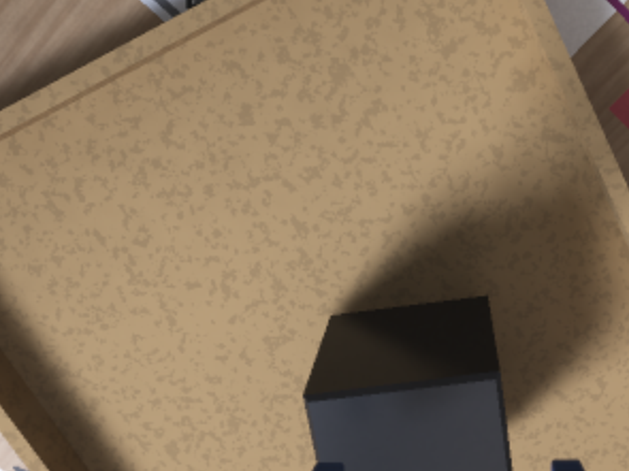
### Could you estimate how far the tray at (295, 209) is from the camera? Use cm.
15.4 cm

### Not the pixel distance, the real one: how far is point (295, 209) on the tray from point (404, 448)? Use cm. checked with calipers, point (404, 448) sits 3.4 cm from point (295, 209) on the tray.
3.4 cm

